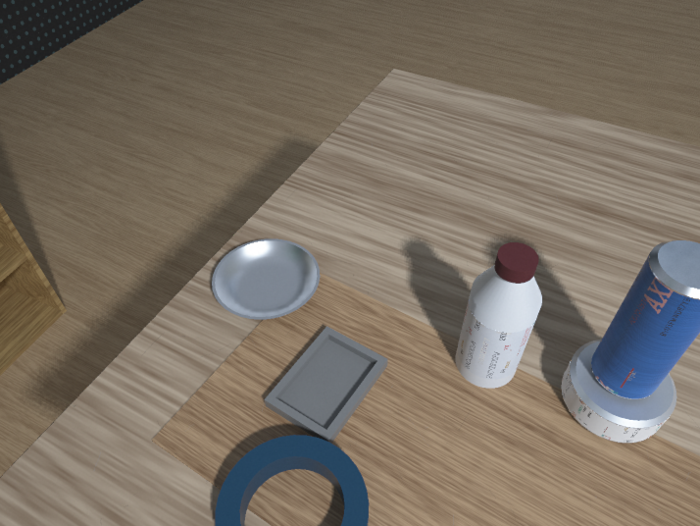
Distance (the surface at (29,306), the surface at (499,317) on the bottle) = 164cm
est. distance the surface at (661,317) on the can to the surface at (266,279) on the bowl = 36.2cm
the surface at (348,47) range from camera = 279.3cm
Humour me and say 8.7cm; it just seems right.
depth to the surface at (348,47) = 279.3cm
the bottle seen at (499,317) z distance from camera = 42.8cm
